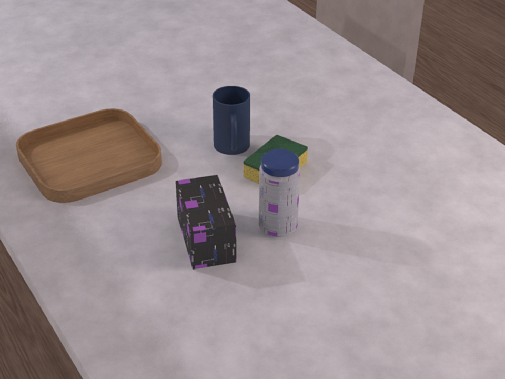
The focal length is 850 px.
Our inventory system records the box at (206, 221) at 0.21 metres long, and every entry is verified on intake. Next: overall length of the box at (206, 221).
0.21 metres
